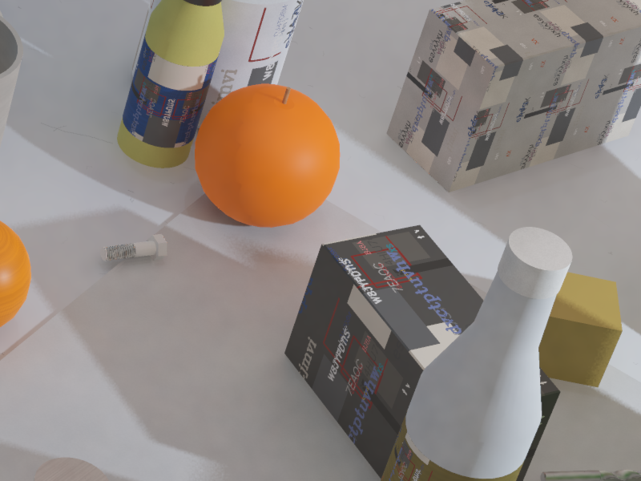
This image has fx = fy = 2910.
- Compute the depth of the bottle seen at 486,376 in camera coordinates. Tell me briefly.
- Looks like 1.33 metres.
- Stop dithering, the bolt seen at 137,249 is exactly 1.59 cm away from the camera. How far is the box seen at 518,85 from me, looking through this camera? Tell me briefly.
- It's roughly 1.7 metres from the lens.
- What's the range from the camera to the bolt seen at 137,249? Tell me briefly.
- 1.59 cm can't be right. It looks like about 1.59 metres.
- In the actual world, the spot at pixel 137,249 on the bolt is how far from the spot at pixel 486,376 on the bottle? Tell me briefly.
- Close to 0.32 metres.
